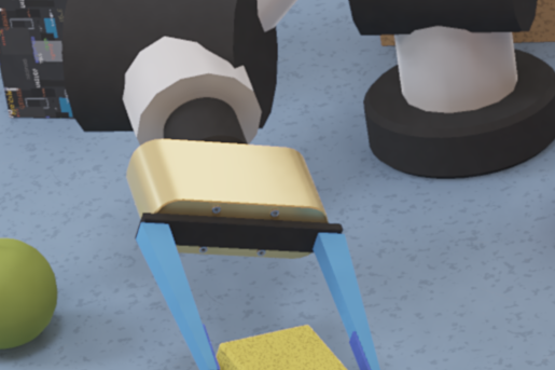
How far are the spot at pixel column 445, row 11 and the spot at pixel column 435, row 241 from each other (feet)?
0.5
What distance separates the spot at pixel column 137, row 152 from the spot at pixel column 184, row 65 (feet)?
0.2
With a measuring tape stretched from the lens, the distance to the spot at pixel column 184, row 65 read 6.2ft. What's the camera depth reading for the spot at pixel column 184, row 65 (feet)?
6.2
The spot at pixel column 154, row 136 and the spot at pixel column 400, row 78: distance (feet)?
0.8
